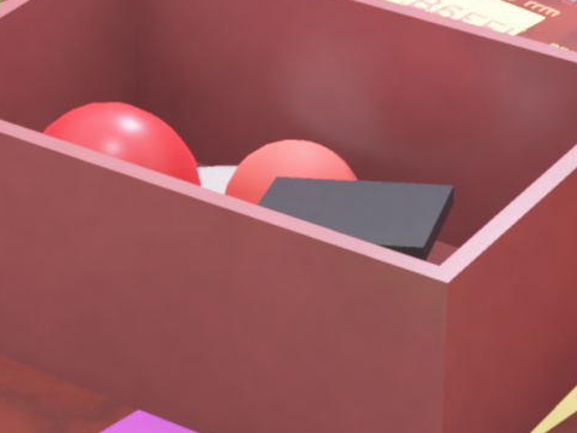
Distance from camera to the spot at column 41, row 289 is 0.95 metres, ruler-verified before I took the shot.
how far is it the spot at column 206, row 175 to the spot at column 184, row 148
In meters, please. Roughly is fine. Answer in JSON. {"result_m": 0.08}
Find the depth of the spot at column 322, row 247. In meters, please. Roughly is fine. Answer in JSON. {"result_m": 0.86}
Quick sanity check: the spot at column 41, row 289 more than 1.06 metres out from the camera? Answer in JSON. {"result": false}
